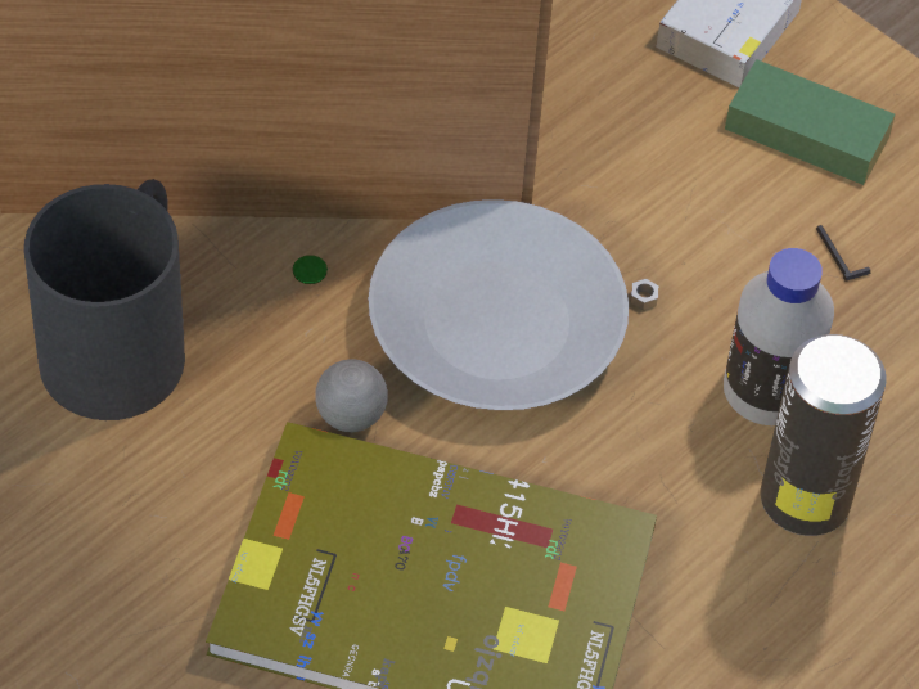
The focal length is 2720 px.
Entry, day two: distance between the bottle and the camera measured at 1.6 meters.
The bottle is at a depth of 1.6 meters.
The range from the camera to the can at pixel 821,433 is 1.53 meters.
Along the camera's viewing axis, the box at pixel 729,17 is 1.85 meters out.
